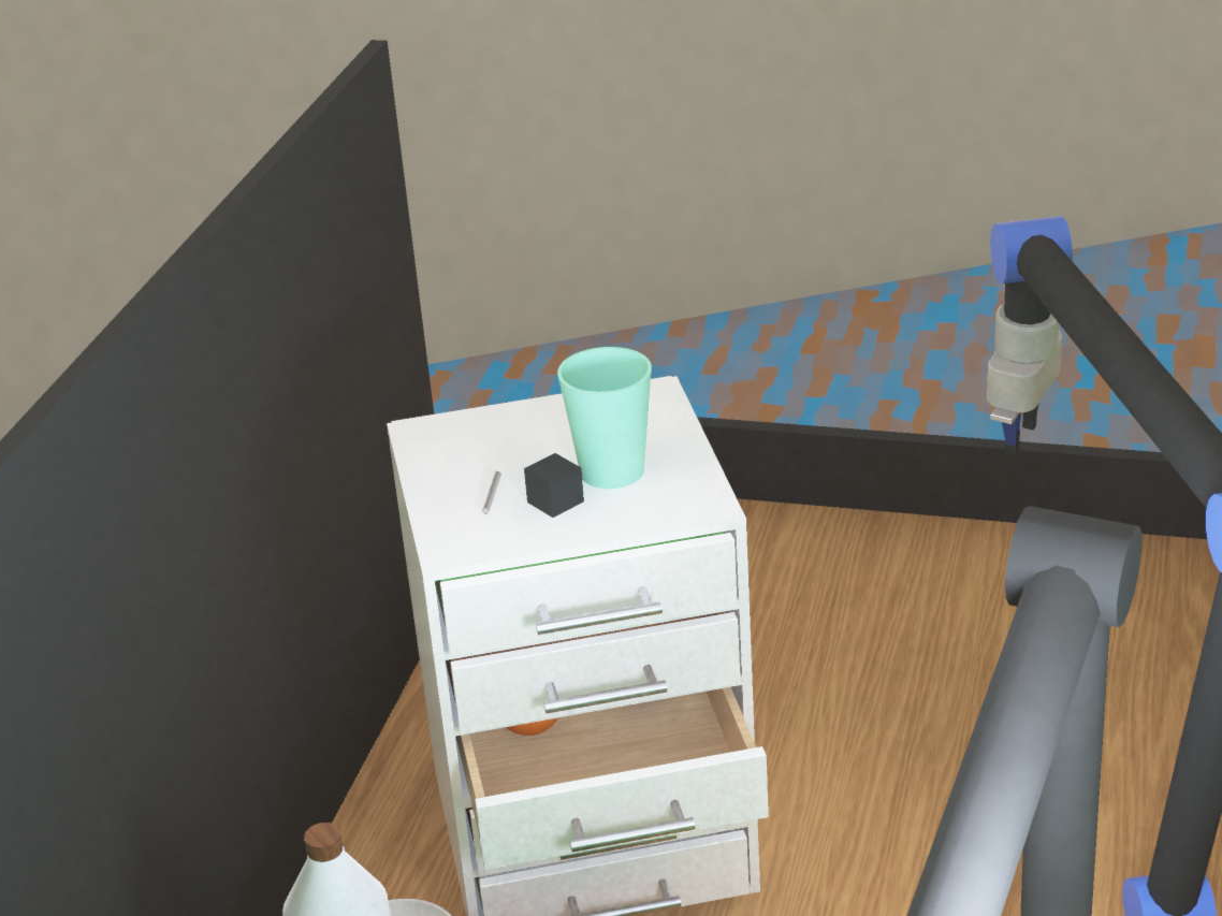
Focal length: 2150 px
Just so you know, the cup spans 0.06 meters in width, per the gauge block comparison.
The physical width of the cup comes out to 0.06 meters.
